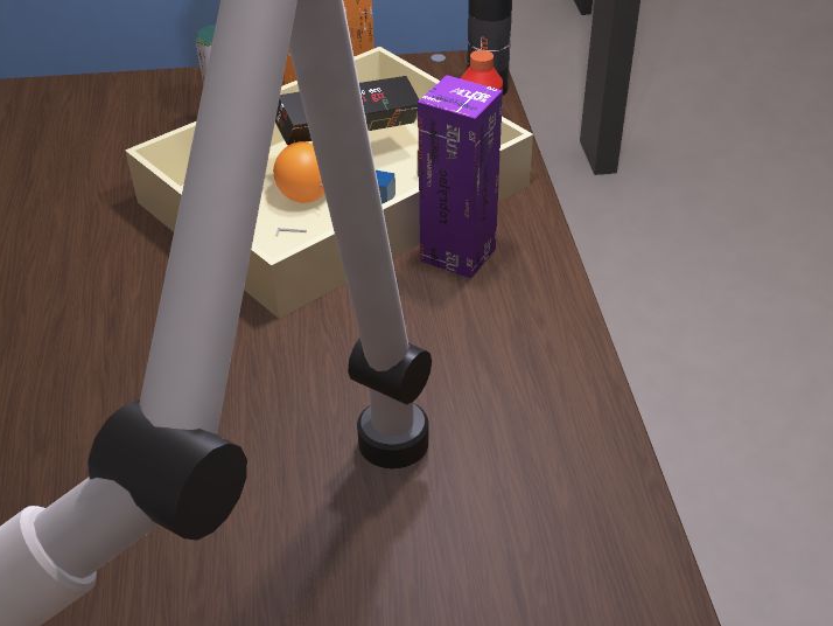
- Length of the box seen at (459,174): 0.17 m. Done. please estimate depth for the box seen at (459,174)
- The depth is 0.917 m.
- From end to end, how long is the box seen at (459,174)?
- It's 0.17 m long.
